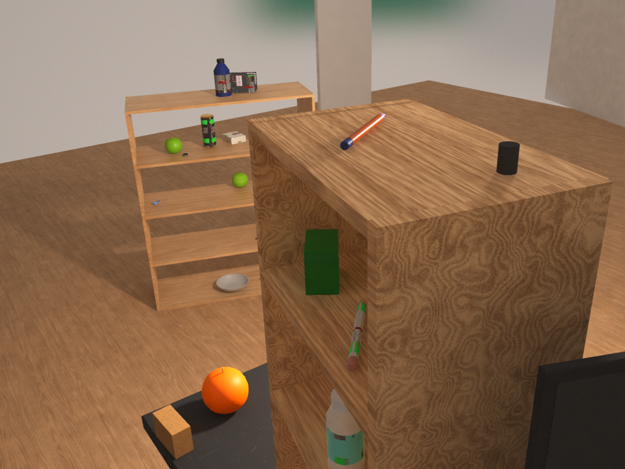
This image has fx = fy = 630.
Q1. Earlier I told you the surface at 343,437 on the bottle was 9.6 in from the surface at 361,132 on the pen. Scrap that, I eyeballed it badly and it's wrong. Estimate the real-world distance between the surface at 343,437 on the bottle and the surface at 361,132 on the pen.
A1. Somewhere around 13 in.

